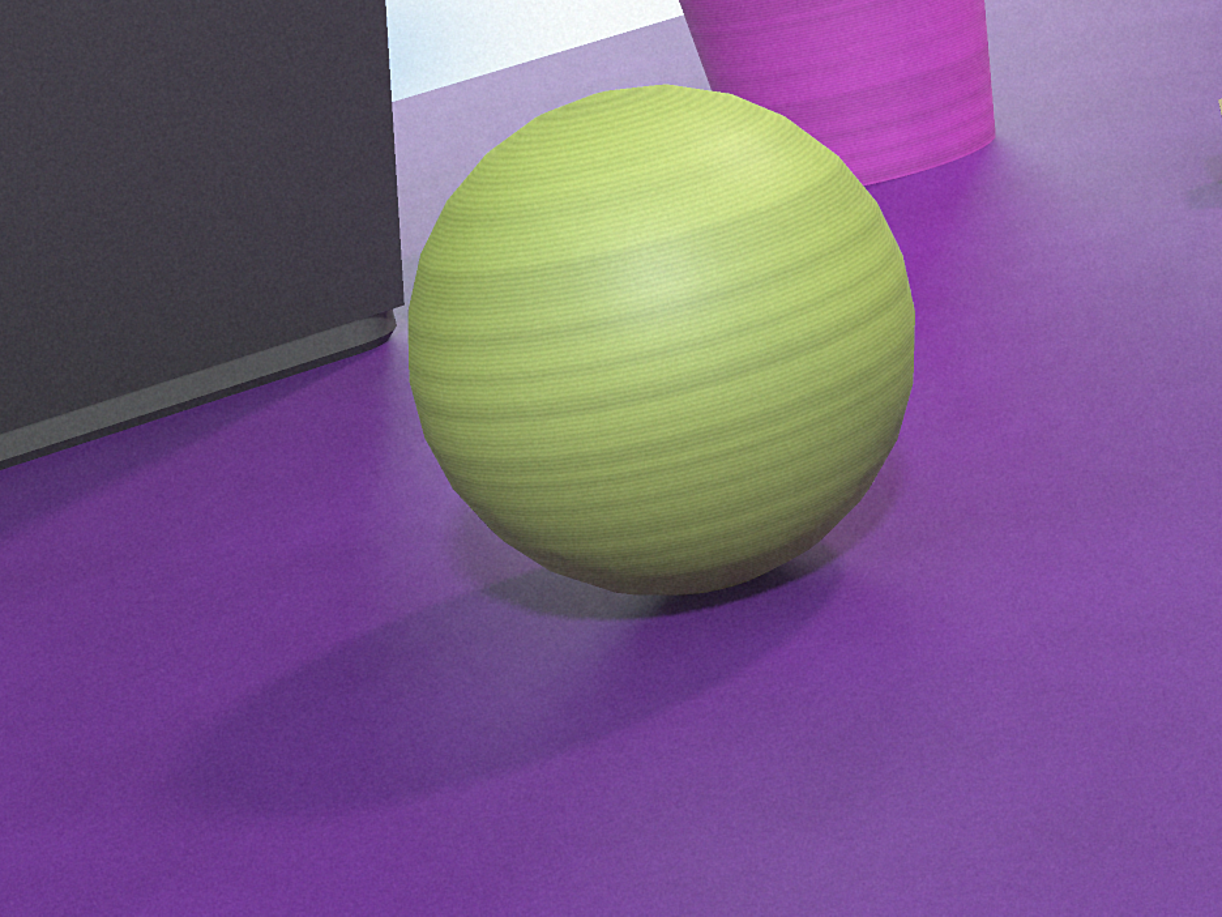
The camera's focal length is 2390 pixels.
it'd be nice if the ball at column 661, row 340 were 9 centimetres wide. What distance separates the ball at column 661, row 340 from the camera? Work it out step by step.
Physical size ≈ 5.4 cm
Edges: (409, 339), (913, 339)
Apparent size = 913 - 409 = 504 px
Distance = focal length × physical size / apparent size = 2390 × 5.4 / 504 = 25.6 cm
